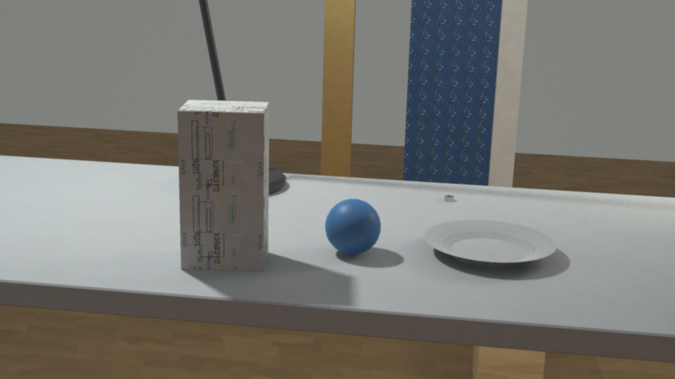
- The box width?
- 97 mm
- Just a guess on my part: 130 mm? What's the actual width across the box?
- 97 mm
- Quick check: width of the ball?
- 65 mm
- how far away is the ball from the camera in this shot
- 1018 mm
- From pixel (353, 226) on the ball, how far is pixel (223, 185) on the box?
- 159 mm
